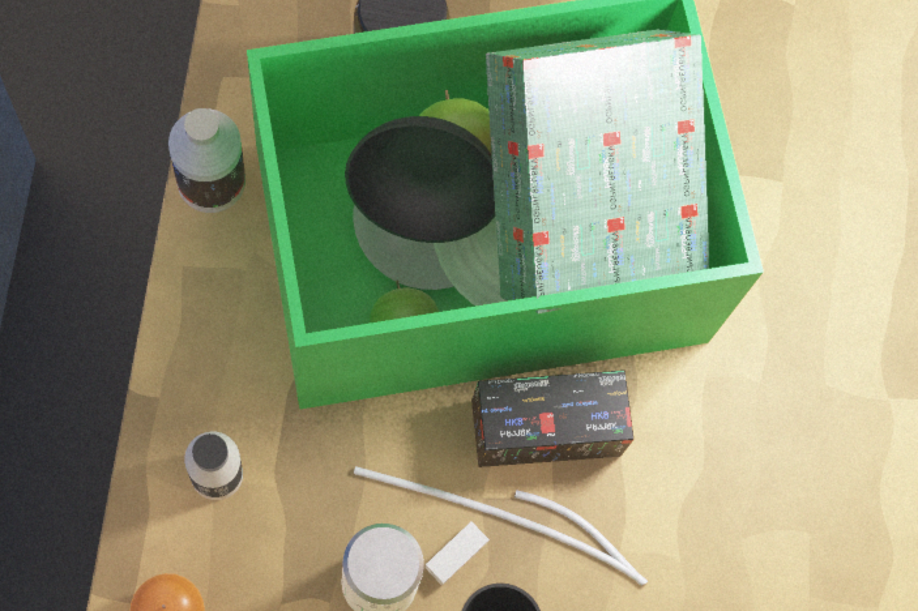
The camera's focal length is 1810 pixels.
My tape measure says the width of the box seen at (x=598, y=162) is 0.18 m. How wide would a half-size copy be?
That comes to 0.09 m.
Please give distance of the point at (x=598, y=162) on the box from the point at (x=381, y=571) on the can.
0.38 m
